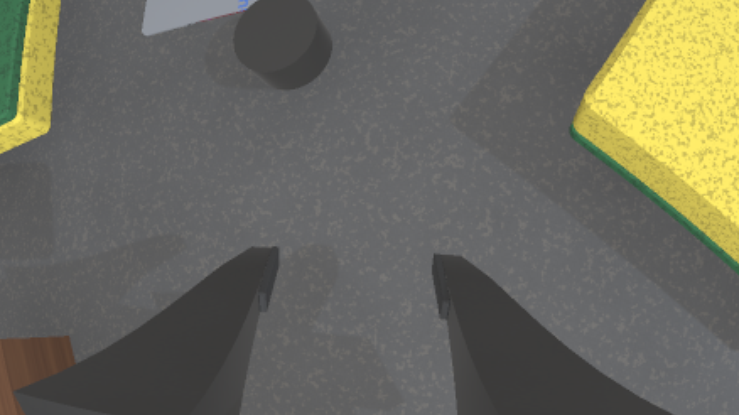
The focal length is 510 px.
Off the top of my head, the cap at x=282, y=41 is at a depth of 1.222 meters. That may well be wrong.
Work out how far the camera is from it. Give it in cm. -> roughly 13.4 cm
